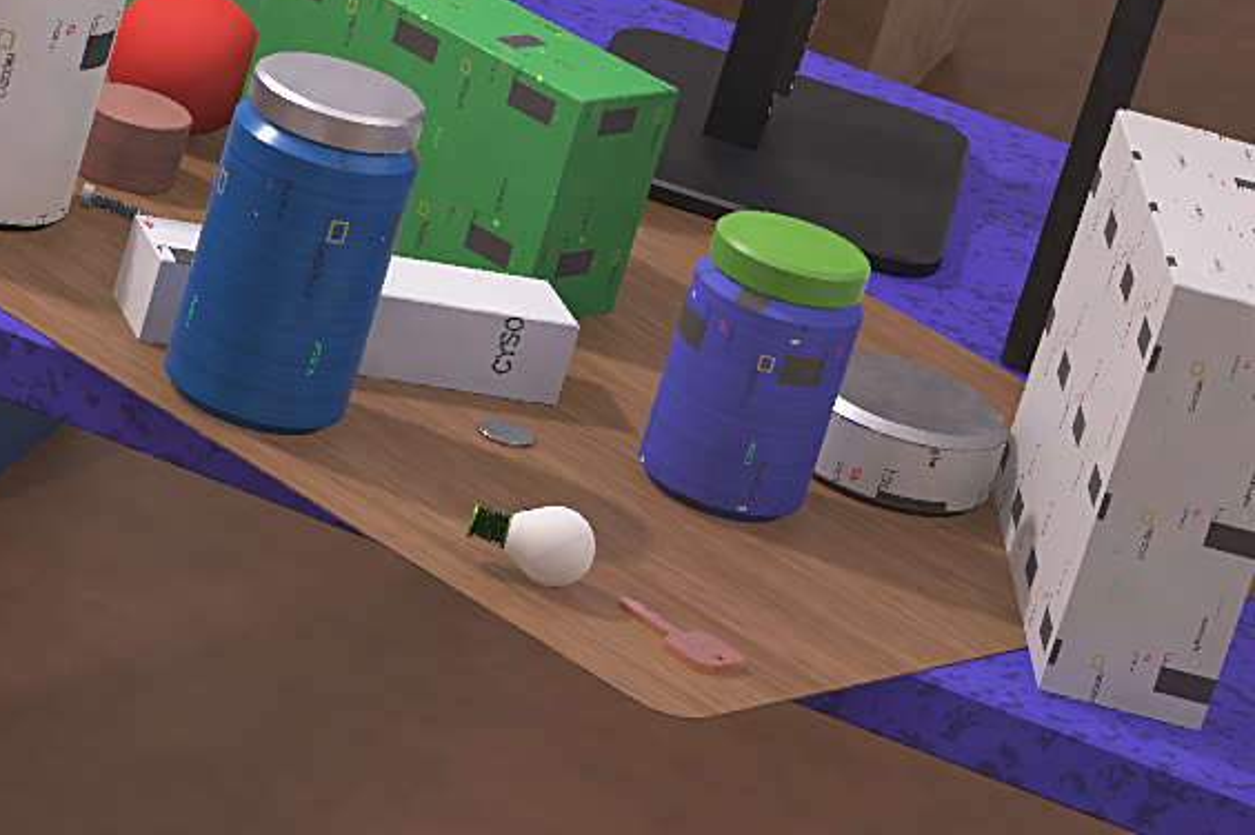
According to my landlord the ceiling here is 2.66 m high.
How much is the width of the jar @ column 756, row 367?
Somewhere near 0.06 m.

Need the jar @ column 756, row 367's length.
Maybe 0.12 m.

